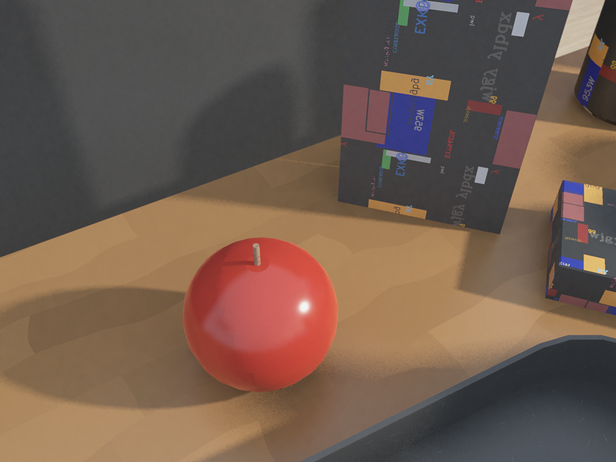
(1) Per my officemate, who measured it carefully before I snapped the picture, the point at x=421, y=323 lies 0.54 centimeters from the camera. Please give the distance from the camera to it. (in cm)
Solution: I think there's been a mix-up: it looks like 29.3 centimeters, not 0.54 centimeters.
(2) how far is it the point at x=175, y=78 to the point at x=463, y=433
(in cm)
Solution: 38.2 centimeters
